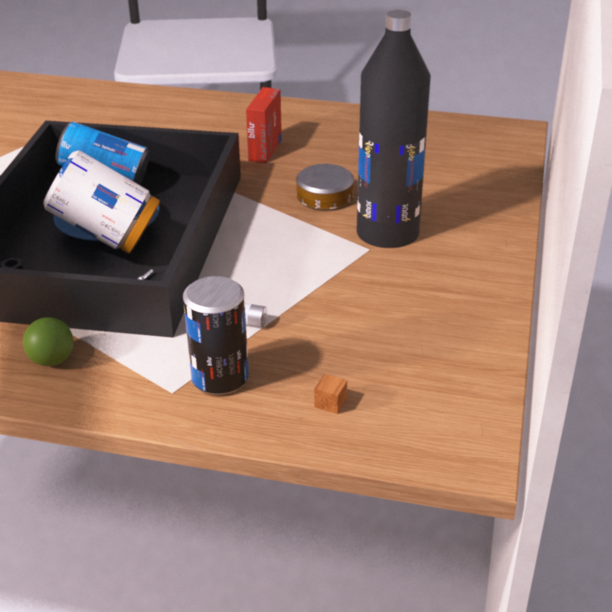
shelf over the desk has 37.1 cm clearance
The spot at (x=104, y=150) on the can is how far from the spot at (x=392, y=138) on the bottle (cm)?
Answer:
43 cm.
